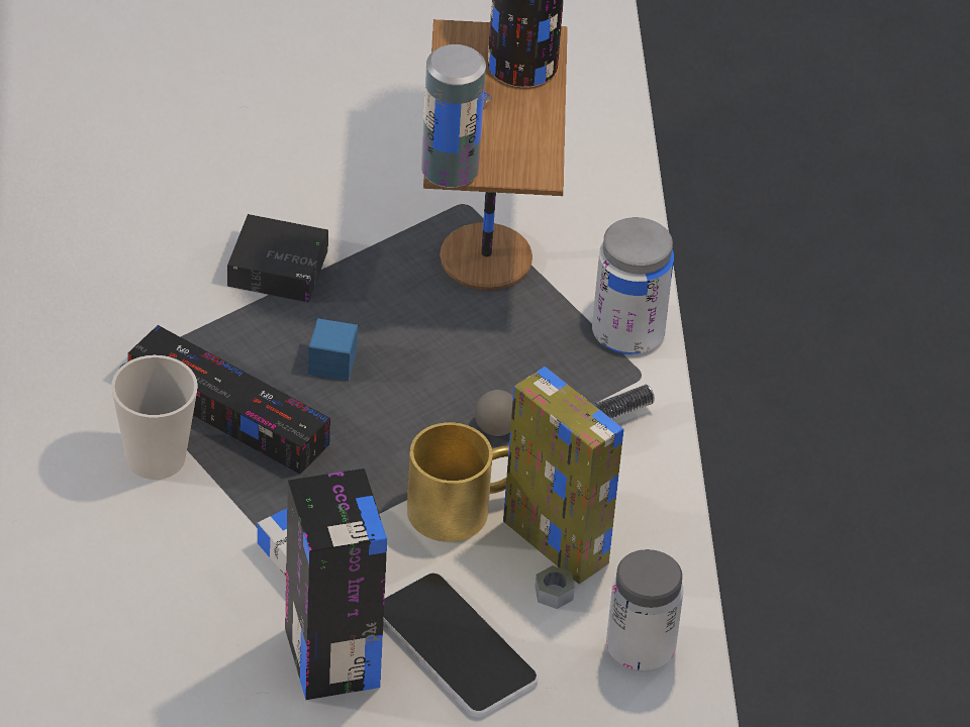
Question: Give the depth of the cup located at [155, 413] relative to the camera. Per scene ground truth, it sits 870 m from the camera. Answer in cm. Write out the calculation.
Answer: 870 m can't be right, so I'll go by the picture.
Physical span ≈ 11.2 cm
Endpoints: (148, 355), (172, 475)
Span in pixels = √((172 - 148)² + (475 - 355)²) = 122 px
Focal length ≈ 3840 px
Depth = focal length · physical span / span in pixels = 3840 · 11.2 / 122 = 352.5 cm
